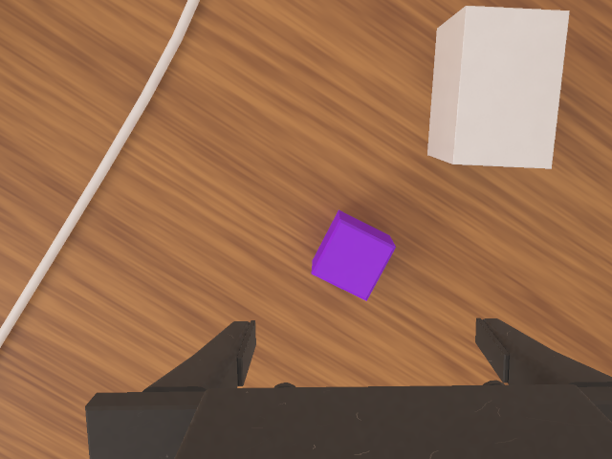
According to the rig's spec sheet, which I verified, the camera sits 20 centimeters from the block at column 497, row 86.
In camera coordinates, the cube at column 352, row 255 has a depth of 24.1 centimeters.
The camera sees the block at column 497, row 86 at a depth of 20 centimeters.
